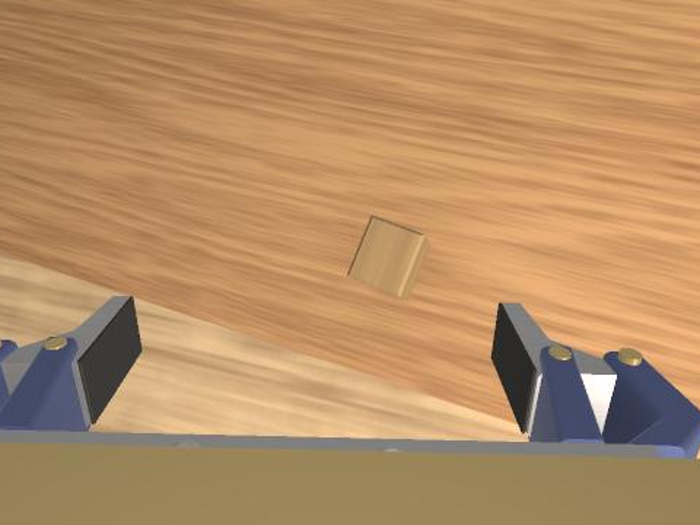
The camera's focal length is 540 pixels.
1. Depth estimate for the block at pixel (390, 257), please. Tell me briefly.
0.224 m from the camera.
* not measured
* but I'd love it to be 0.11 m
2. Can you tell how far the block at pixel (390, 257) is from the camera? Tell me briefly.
0.224 m, roughly.
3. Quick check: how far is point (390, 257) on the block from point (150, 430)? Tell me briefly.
Estimated: 0.156 m.
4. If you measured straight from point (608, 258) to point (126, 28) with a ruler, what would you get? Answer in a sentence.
The distance is about 0.283 m.
